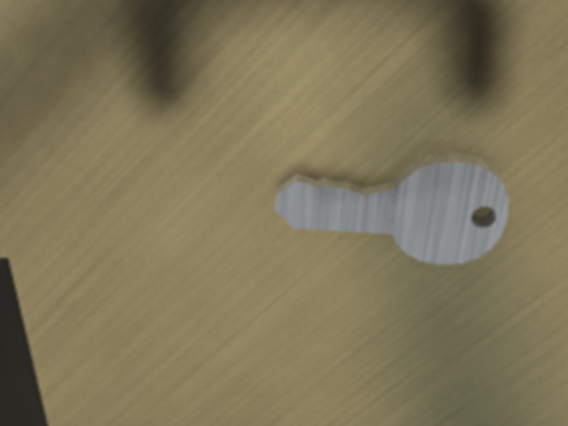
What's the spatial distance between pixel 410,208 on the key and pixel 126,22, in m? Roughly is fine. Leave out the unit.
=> 0.05
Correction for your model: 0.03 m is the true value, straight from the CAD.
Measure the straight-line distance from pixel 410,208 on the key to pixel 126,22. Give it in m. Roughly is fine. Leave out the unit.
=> 0.03
